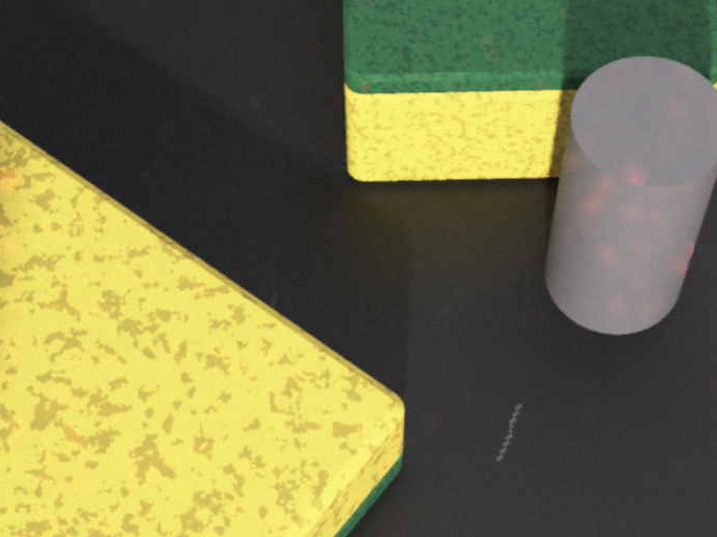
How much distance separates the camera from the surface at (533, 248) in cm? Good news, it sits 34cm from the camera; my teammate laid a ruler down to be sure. 34 centimeters
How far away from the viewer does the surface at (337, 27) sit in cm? roughly 36.8 centimeters
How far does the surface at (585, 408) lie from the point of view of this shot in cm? roughly 32.2 centimeters
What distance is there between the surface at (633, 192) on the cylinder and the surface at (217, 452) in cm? roughly 8.4 centimeters
